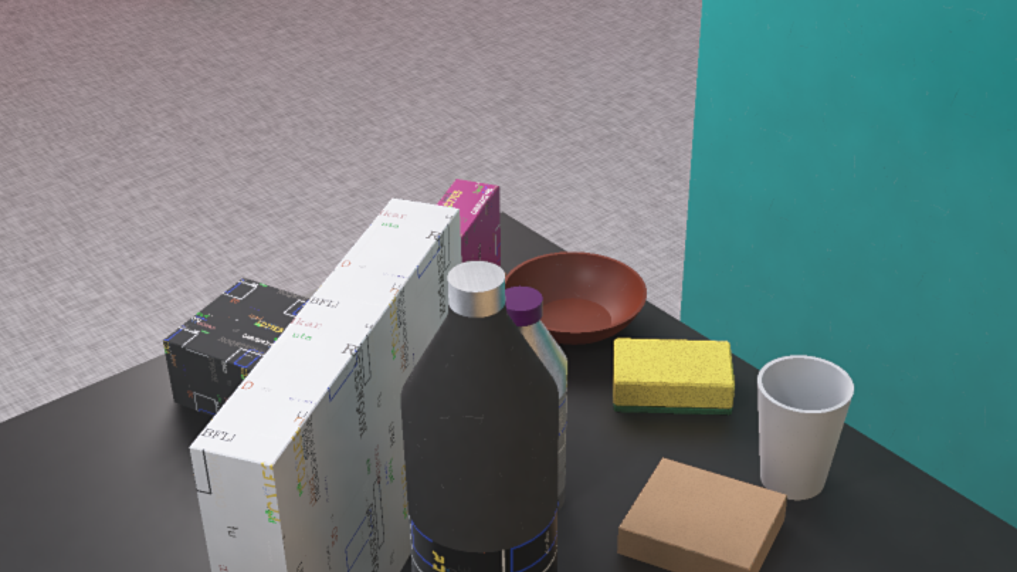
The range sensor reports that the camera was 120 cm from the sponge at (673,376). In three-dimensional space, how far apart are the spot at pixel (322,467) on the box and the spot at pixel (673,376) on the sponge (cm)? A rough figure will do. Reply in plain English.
Taking depth into account, the spot at pixel (322,467) on the box and the spot at pixel (673,376) on the sponge are 41 cm apart.
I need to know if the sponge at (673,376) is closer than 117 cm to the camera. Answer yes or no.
no
